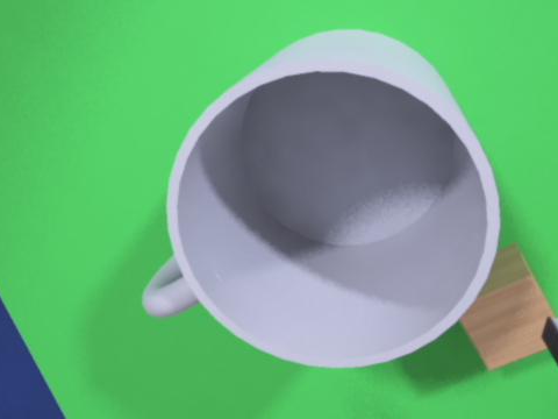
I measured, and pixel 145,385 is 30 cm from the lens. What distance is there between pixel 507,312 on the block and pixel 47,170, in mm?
198 mm

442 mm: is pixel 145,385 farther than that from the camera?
no

